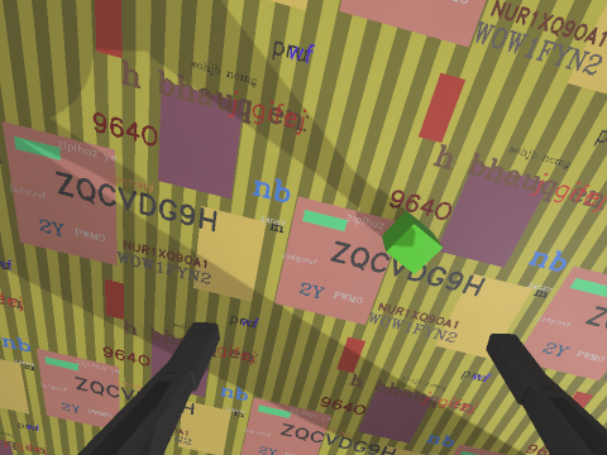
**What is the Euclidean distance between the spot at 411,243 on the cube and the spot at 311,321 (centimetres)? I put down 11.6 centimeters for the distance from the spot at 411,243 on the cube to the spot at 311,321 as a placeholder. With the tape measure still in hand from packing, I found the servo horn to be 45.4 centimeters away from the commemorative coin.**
8.2

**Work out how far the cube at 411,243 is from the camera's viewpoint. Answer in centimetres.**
14.2

